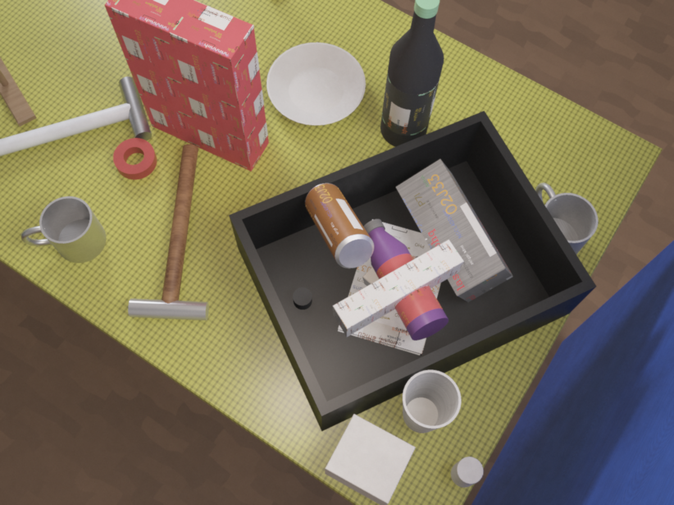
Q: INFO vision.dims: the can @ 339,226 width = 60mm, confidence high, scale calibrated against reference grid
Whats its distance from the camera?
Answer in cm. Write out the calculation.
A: True size: about 6.0 cm (as stated)
Edge pixels: (321, 235), (355, 216)
Size in the image = sqrt((355 - 321)^2 + (235 - 216)^2) = 39 px
Focal length: about 750 px
Distance = focal length * true size / size in the image = 750 * 6.0 / 39 = 115.4 cm
